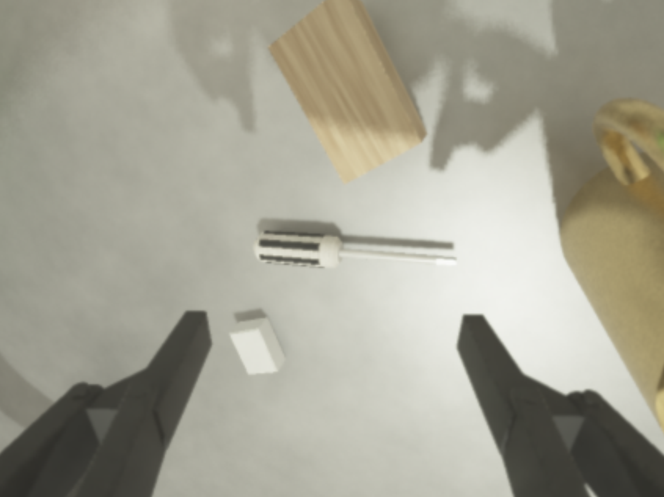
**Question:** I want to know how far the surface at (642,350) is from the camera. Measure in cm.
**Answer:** 10.3 centimetres

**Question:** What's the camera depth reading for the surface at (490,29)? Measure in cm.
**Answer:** 16.8 centimetres

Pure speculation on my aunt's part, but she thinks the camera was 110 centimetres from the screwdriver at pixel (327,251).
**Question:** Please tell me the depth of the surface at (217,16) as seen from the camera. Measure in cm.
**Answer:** 20.1 centimetres

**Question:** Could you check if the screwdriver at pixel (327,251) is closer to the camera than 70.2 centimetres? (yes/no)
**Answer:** Yes

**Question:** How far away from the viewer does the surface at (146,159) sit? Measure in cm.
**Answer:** 24.9 centimetres

